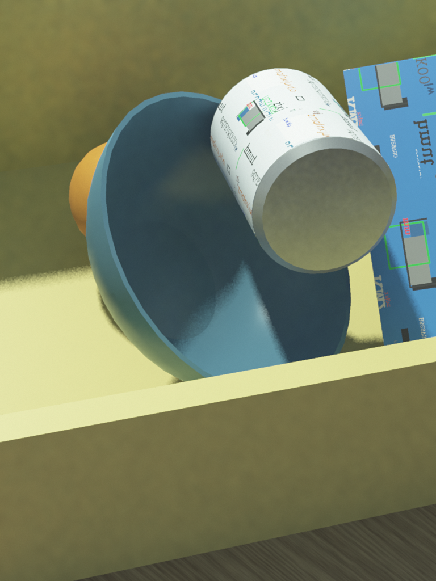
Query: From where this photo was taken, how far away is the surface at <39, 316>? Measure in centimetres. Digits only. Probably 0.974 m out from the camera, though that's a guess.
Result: 78.5
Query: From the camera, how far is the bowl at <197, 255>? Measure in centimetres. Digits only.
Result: 74.4
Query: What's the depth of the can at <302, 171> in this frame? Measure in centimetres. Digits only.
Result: 61.9
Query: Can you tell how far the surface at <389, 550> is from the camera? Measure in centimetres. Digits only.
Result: 72.4
